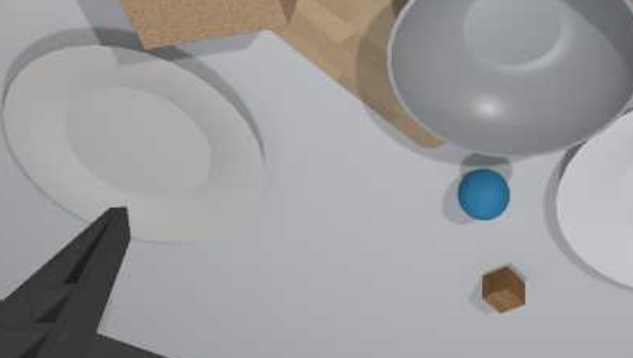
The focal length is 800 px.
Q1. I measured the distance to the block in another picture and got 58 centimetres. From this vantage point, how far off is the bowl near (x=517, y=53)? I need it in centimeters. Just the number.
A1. 53.6

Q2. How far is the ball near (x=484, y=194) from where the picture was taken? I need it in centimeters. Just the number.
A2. 59.8

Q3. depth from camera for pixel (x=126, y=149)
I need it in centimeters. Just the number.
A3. 67.4

